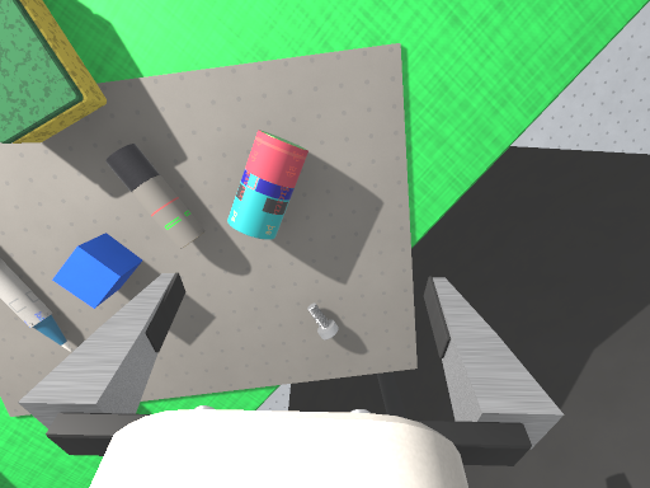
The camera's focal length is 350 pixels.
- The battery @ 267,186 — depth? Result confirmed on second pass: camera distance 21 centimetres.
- 21 centimetres
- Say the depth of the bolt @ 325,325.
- 26.5 centimetres
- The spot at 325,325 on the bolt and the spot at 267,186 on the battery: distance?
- 11.7 centimetres
